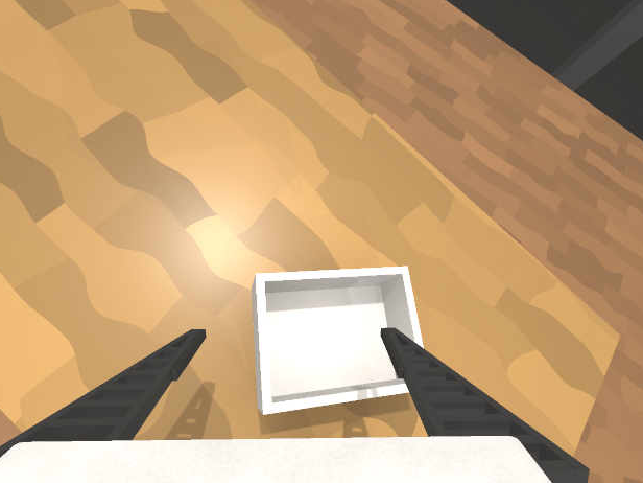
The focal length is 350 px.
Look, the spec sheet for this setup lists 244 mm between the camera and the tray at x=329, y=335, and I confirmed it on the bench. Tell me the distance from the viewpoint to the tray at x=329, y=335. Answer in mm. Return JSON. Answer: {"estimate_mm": 244}
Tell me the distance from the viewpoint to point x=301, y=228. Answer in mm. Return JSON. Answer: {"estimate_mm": 269}
